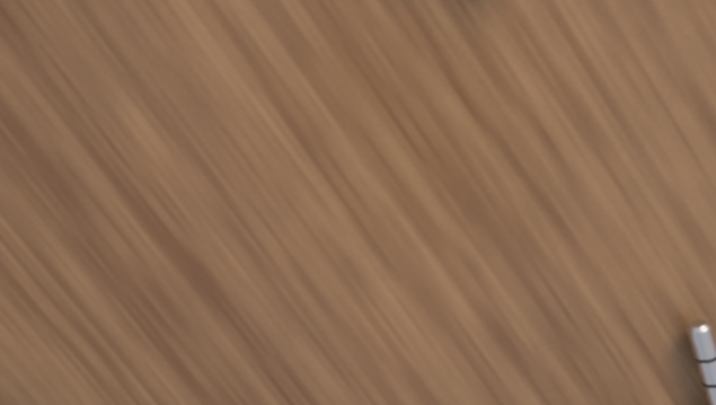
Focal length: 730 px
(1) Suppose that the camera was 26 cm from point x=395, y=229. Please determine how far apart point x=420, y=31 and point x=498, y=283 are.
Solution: 9.3 cm.
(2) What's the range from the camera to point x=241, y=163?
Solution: 25.9 cm.
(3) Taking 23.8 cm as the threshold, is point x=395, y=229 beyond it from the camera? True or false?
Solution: True.
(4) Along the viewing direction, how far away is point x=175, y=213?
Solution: 26.5 cm.
